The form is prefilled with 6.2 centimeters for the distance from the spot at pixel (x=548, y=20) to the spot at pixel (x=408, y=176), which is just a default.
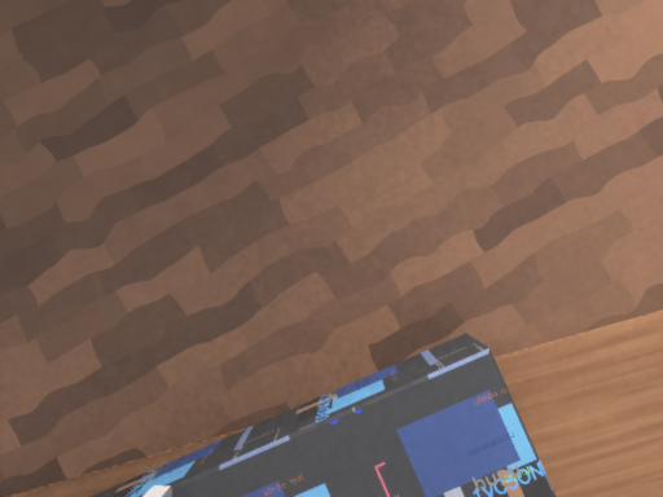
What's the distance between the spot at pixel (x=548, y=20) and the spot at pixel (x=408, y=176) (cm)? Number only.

6.5

